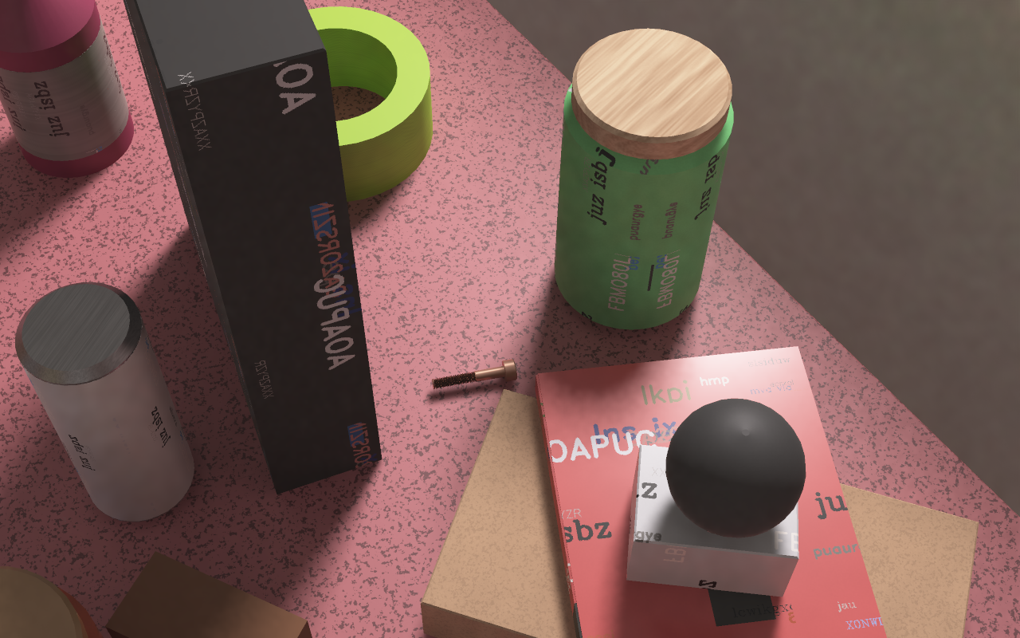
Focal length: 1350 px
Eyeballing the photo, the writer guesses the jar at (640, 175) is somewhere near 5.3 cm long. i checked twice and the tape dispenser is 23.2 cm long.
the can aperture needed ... 5.1 cm.
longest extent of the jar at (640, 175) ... 16.3 cm.
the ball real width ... 5.5 cm.
